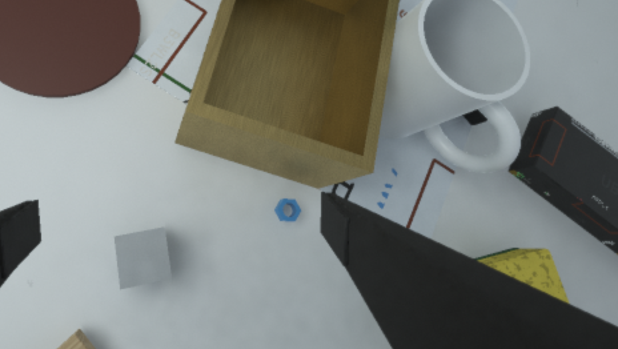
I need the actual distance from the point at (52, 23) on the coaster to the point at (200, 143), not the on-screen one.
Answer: 116 mm.
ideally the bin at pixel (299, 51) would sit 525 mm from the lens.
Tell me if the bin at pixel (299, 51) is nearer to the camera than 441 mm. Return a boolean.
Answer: True
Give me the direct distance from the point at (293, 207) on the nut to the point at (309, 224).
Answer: 16 mm.
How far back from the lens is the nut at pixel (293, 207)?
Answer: 249 mm.
